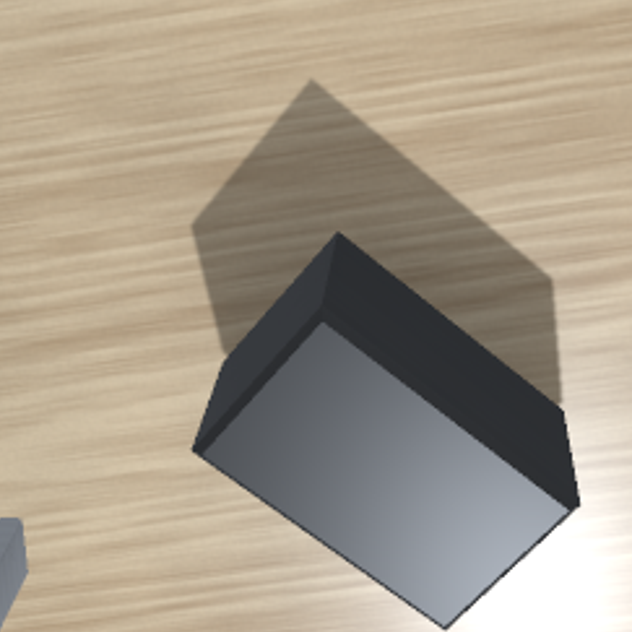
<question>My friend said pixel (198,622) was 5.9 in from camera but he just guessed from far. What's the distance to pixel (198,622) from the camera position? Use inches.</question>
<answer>7.8 in</answer>
